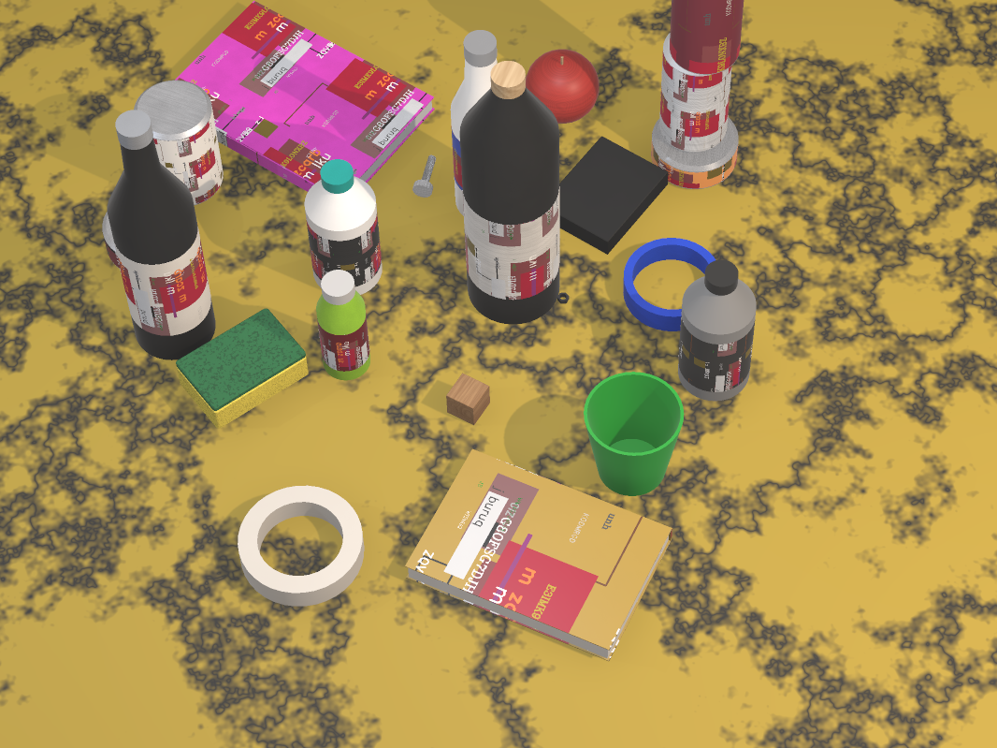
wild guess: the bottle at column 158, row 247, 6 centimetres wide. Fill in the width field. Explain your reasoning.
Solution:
Distance ≈ 238.8 cm
Endpoints: (114, 243), (197, 225)
Span in pixels = √((197 - 114)² + (243 - 225)²) = 85 px
Focal length ≈ 2690 px
Actual span = distance × span in pixels / focal length = 238.8 × 85 / 2690 = 7.5 cm
